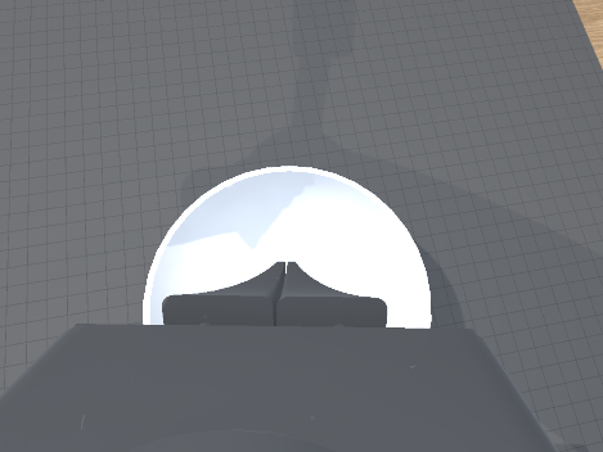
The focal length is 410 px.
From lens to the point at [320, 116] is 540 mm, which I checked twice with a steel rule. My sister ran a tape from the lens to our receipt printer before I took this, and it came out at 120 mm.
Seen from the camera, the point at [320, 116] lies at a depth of 540 mm.
